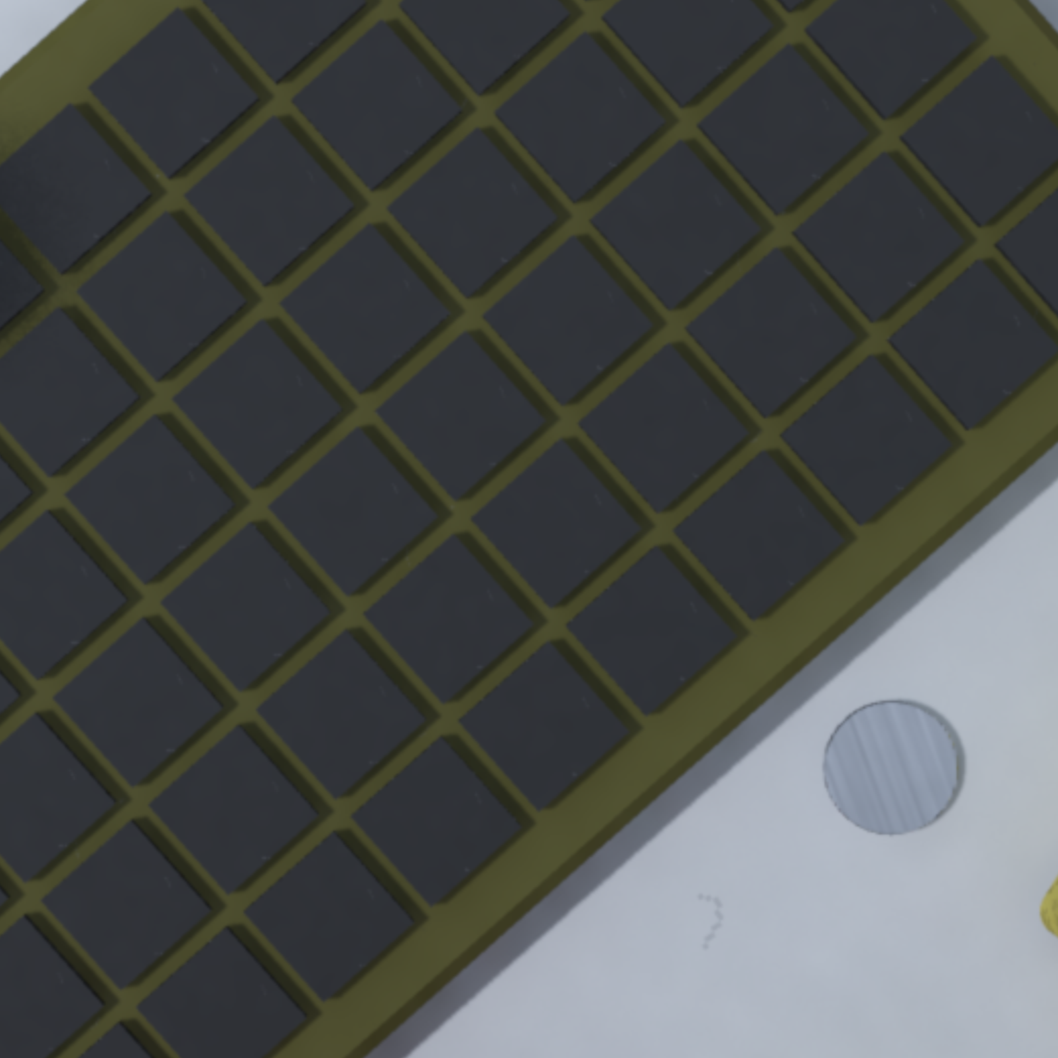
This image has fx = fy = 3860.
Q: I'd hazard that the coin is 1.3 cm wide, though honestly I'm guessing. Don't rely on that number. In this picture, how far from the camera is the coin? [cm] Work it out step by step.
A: Real size ≈ 1.8 cm
Edge pixels: (823, 767), (957, 767)
Apparent size = 957 − 823 = 134 px
Depth = focal length × real size ÷ apparent size = 3860 × 1.8 ÷ 134 = 51.9 cm
